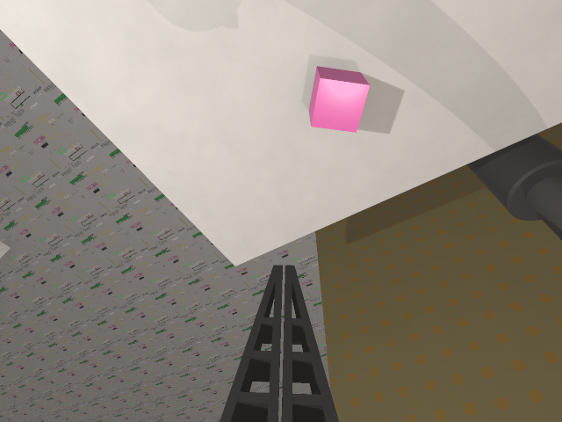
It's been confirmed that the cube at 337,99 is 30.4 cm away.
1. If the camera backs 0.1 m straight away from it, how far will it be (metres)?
0.404 m
